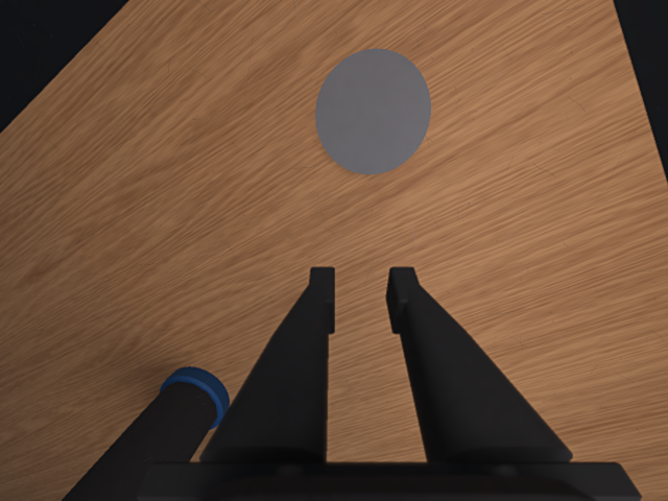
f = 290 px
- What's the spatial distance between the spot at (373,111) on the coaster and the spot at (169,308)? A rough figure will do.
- 0.32 metres
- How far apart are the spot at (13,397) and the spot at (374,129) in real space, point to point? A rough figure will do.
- 0.68 metres
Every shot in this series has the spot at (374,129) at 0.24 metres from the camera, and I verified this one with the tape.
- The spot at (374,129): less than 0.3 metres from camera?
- Yep
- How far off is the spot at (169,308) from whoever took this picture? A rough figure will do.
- 0.34 metres
